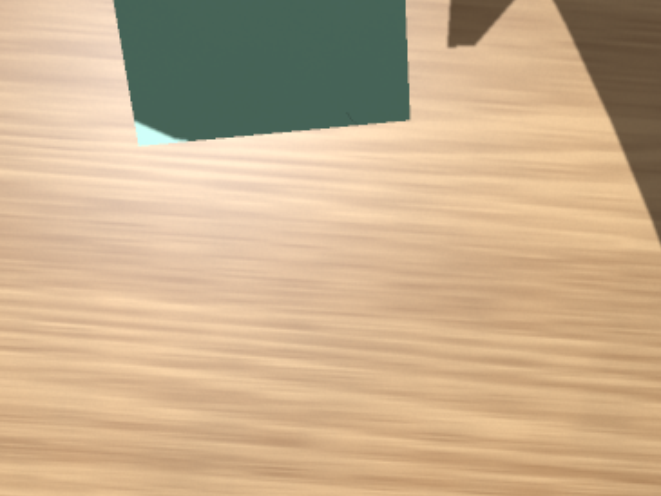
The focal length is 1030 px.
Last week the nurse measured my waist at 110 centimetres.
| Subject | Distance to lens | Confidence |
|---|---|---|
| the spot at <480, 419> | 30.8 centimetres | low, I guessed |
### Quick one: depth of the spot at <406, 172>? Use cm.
28.2

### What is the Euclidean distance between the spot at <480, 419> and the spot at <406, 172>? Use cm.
8.6

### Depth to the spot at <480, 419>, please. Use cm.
31.9

